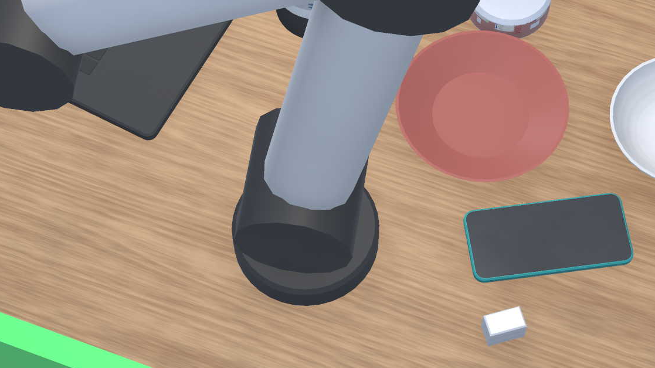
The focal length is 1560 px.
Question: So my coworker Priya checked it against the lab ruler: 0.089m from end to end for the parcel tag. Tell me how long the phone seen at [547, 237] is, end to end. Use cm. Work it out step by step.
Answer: Distance ≈ 147.5 cm
Edges: (468, 247), (627, 227)
Span in pixels = √((627 − 468)² + (247 − 227)²) = 160 px
True span = distance × span in pixels / focal length = 147.5 × 160 / 1560 = 15.1 cm
